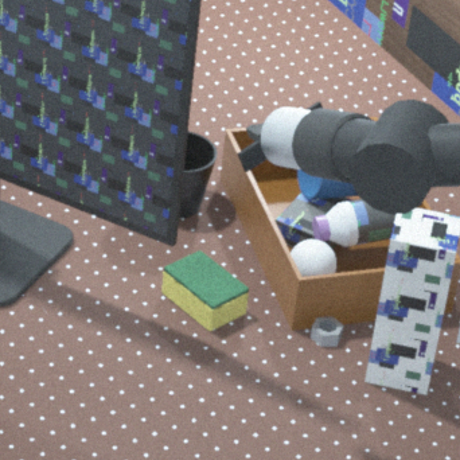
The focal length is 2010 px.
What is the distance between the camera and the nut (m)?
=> About 2.29 m from the camera.
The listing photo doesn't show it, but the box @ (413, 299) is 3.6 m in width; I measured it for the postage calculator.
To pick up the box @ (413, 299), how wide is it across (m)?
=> Roughly 0.07 m. The 3.6 m figure must have the wrong number or unit.
